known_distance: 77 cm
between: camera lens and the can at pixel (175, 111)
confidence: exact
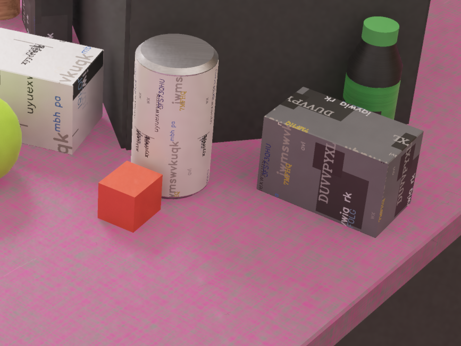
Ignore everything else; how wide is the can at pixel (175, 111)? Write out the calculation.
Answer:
Depth = 77.0 cm (as stated)
Endpoints: (133, 114), (213, 118)
Size in pixels = sqrt((213 - 133)^2 + (118 - 114)^2) = 80 px
Focal length ≈ 1310 px
True size = depth * size in pixels / focal length = 77.0 * 80 / 1310 = 4.7 cm
